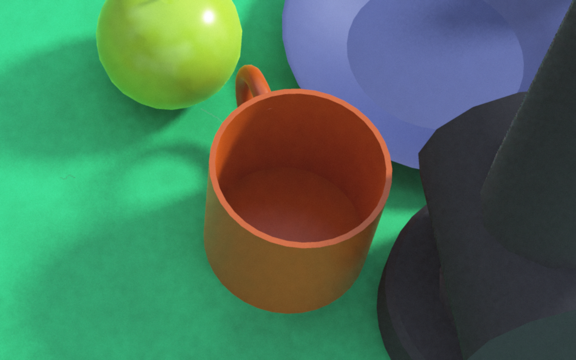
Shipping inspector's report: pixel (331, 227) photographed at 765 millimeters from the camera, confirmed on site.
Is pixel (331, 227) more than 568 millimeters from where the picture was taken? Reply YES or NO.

YES.

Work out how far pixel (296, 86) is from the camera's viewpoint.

Approximately 823 millimeters.

